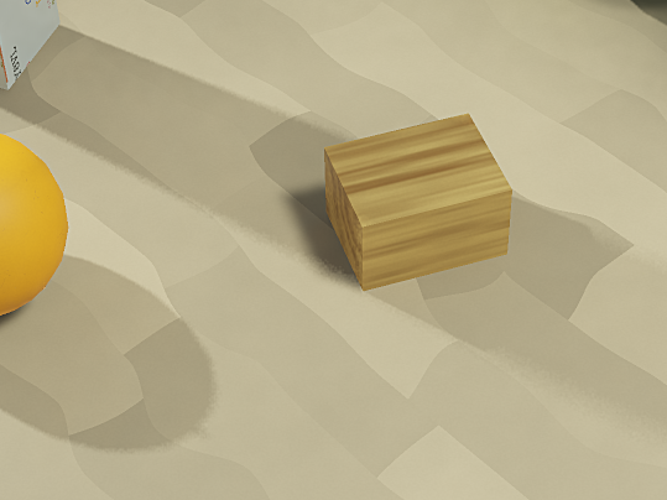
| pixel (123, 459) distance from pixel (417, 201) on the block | 137 millimetres |
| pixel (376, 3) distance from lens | 748 millimetres |
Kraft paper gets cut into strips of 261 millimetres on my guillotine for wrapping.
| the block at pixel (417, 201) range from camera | 618 millimetres |
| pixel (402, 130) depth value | 644 millimetres |
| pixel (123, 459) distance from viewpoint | 583 millimetres |
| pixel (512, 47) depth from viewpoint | 726 millimetres |
